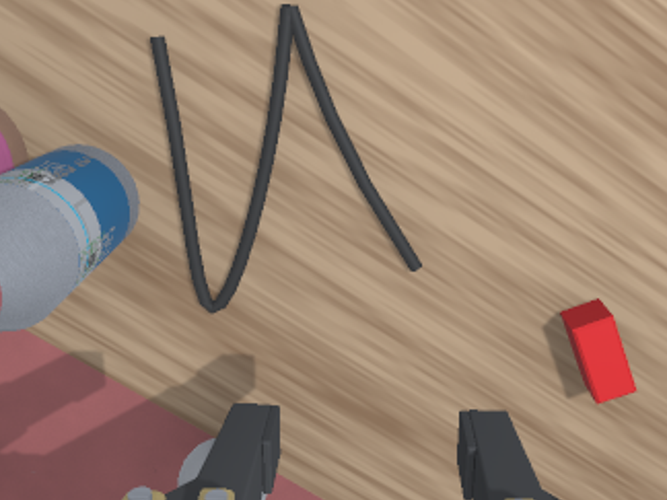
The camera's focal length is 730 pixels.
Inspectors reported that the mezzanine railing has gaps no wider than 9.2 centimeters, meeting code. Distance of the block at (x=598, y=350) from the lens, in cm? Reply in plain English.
About 32.1 centimetres.
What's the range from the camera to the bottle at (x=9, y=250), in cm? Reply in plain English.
Roughly 22.9 centimetres from the viewpoint.
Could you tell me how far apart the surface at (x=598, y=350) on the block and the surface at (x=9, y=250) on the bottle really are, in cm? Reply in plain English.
Looks like 24 centimetres.
